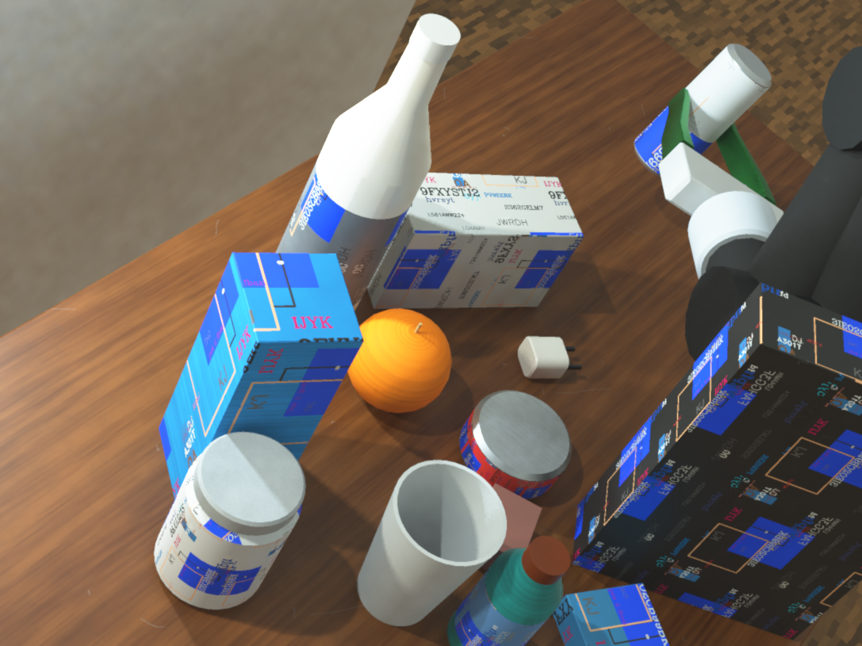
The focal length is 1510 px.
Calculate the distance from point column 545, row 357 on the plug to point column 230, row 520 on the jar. 385 millimeters
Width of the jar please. 74 millimeters
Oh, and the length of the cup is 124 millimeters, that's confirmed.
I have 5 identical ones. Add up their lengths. 620 millimeters
